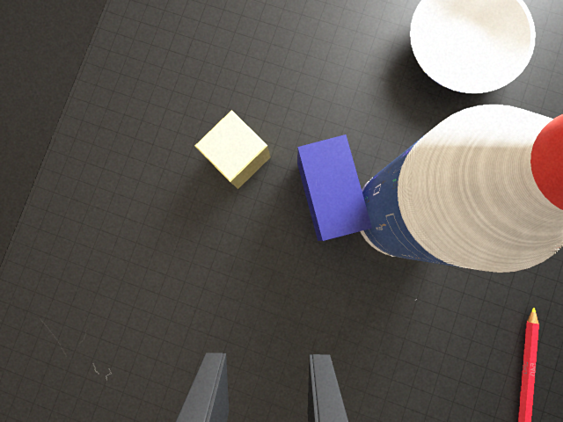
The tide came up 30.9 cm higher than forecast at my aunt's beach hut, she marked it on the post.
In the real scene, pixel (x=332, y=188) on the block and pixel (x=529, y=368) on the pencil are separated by 19.2 cm, point to point.
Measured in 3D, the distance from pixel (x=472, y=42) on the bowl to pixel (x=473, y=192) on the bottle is 21.7 cm.
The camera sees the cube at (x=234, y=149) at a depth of 24.3 cm.
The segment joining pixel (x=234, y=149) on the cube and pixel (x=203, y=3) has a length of 14.1 cm.
